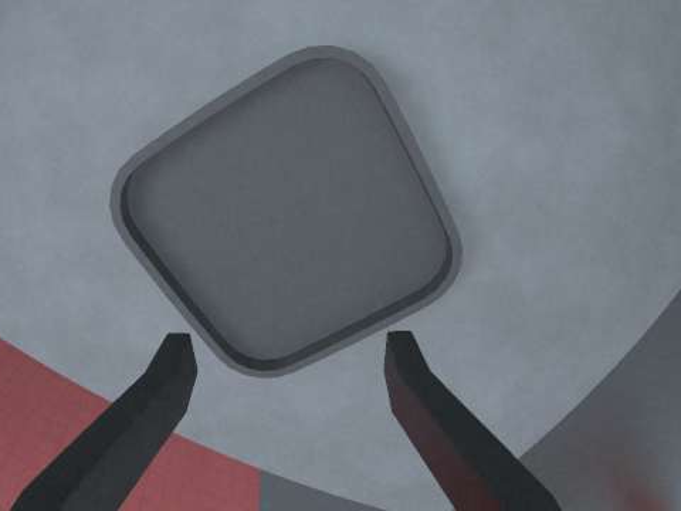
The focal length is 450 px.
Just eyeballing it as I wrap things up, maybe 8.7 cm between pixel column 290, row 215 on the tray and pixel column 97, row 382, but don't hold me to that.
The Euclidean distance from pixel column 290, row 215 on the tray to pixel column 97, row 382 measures 16.3 cm.
